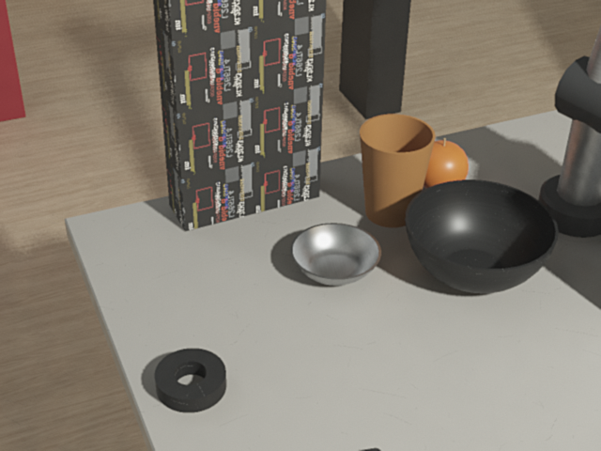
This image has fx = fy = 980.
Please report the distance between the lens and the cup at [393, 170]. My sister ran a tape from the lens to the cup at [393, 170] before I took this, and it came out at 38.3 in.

Along the camera's viewing axis, the cup at [393, 170] is 38.3 in out.

